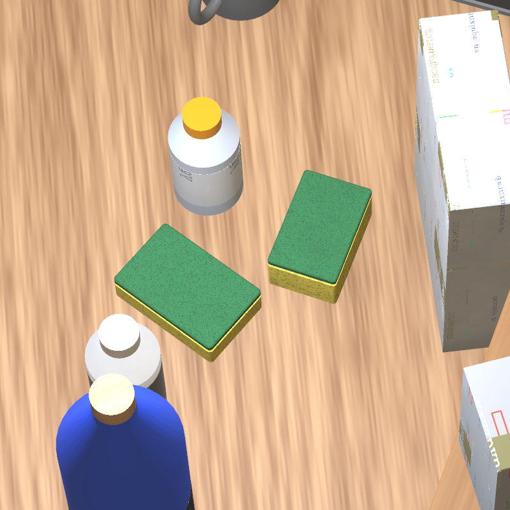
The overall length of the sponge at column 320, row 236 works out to 0.09 m.
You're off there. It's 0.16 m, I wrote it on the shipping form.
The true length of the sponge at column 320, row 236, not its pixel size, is 0.16 m.
